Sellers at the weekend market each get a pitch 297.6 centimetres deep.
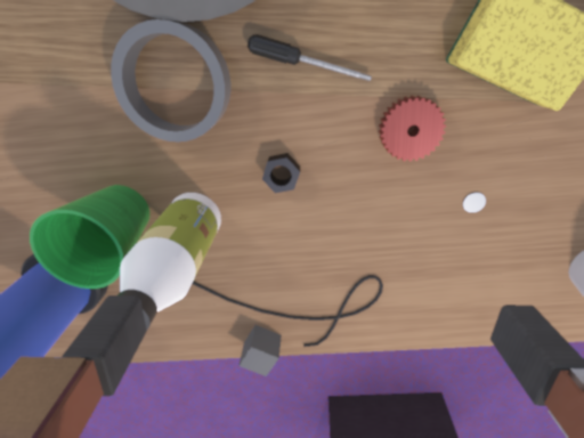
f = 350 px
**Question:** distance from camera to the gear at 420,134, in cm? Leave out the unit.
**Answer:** 30.2

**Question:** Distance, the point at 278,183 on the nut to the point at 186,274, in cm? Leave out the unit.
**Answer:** 12.3

